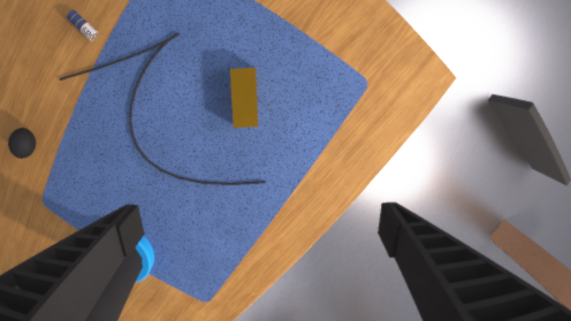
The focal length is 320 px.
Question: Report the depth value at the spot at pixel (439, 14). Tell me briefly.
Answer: Roughly 107.3 centimeters from the viewpoint.

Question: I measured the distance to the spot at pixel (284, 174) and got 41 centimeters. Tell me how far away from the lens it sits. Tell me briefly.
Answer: The answer is 41 centimeters.

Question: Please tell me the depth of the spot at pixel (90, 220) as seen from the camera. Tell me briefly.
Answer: The camera is 40.5 centimeters from the spot at pixel (90, 220).

